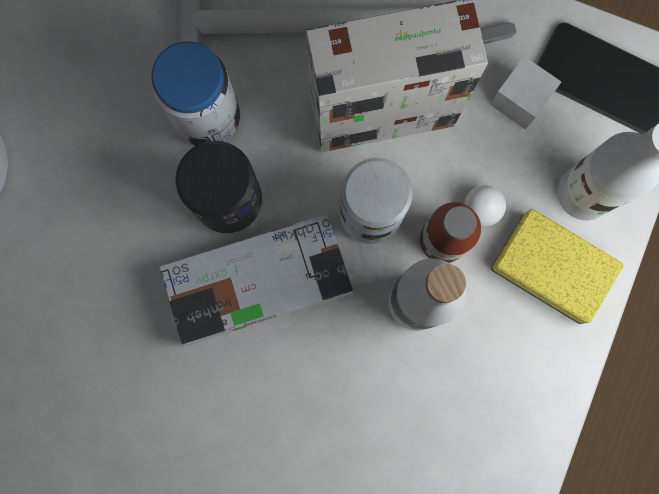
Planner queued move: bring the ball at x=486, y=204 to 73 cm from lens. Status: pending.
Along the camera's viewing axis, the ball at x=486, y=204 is 87 cm out.
